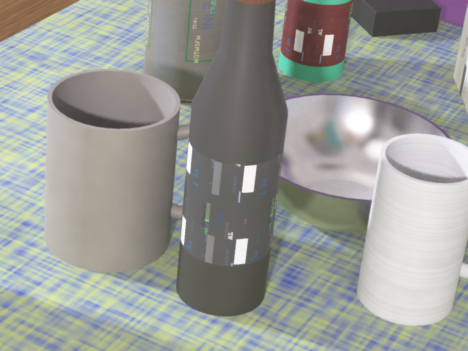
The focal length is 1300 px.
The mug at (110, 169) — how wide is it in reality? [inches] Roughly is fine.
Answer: Approximately 3 inches.
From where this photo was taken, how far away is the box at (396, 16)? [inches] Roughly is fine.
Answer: Approximately 49 inches.
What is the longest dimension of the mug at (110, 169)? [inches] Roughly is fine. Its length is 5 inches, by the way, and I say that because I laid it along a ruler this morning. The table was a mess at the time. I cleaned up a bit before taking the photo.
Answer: 5 inches.
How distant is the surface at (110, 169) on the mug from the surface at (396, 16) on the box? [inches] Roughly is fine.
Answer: Approximately 18 inches.
